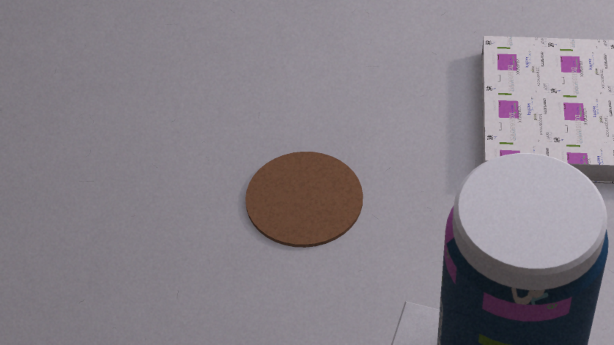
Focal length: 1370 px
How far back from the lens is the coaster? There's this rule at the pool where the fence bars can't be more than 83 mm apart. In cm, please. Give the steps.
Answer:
Actual span: about 9.4 cm
Edges: (245, 199), (362, 199)
Apparent span = 362 - 245 = 117 px
Distance from the camera = focal length * actual span / apparent span = 1370 * 9.4 / 117 = 110.1 cm
